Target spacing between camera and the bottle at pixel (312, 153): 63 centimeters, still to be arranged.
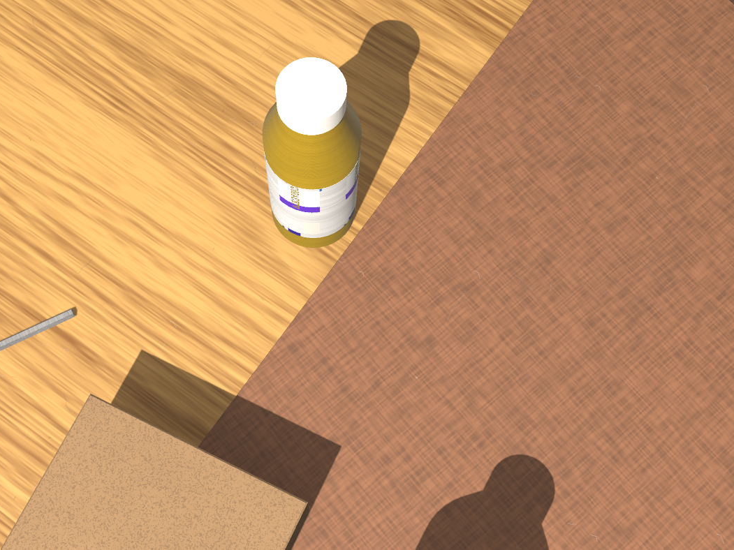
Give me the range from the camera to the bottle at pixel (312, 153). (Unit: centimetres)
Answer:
43 centimeters.
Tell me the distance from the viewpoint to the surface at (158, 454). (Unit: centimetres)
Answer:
44 centimeters.
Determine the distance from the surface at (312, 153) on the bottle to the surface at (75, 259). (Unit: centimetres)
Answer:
17 centimeters.
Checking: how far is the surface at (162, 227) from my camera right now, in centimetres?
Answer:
53 centimeters.
